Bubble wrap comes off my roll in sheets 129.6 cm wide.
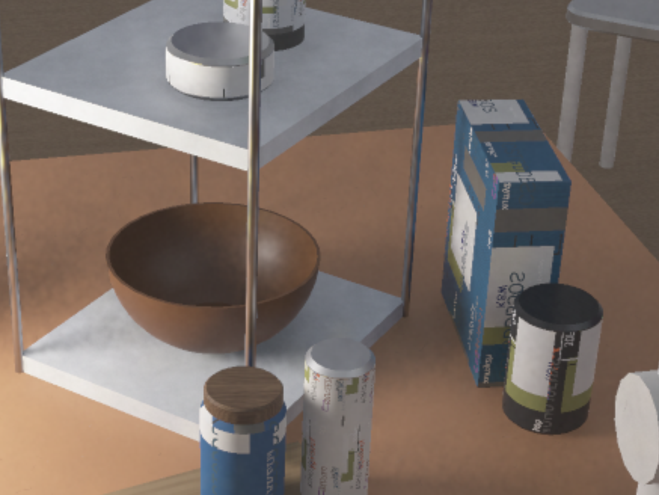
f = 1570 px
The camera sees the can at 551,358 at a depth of 128.3 cm.
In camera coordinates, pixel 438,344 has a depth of 144.1 cm.
